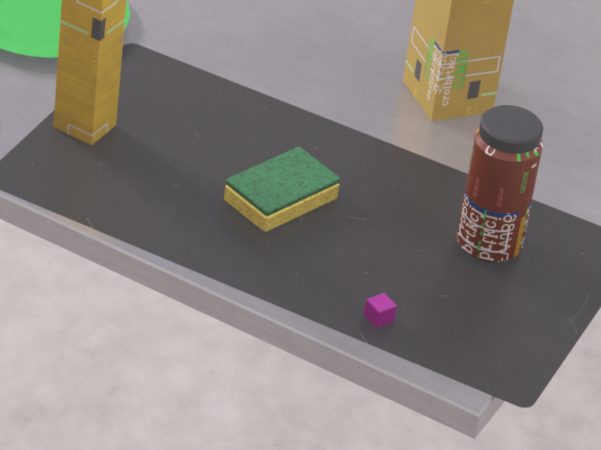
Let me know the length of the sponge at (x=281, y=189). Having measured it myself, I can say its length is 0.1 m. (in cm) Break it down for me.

Actual size ~ 10.0 cm (given)
No estimate is needed, so the answer is 10.0 cm.
